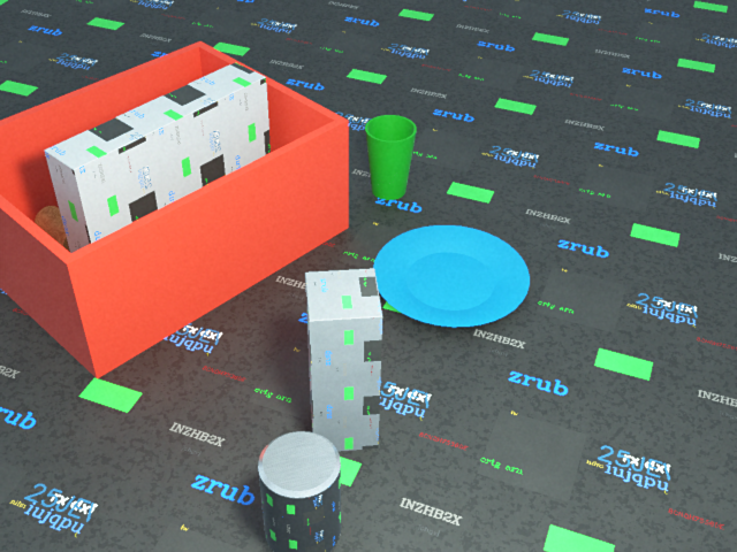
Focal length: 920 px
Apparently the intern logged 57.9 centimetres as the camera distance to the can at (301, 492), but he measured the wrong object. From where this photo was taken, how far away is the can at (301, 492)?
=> approximately 79.8 centimetres
